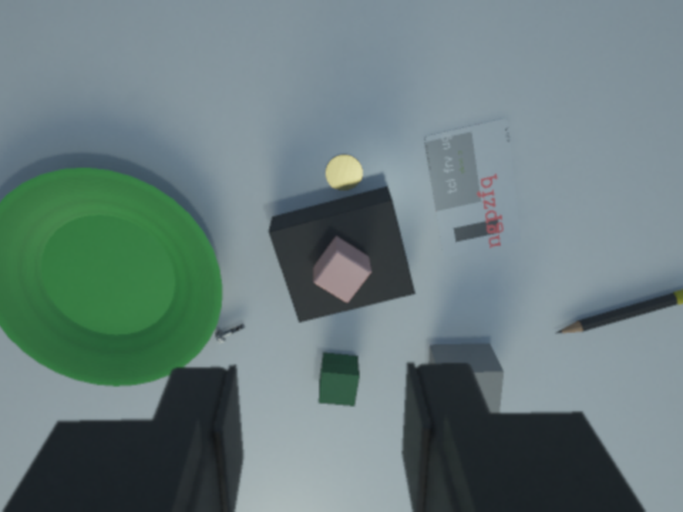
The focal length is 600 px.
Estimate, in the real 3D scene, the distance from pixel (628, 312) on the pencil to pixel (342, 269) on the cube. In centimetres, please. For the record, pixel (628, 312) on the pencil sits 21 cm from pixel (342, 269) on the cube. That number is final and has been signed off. 21 cm
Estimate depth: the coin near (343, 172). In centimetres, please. 37.7 cm
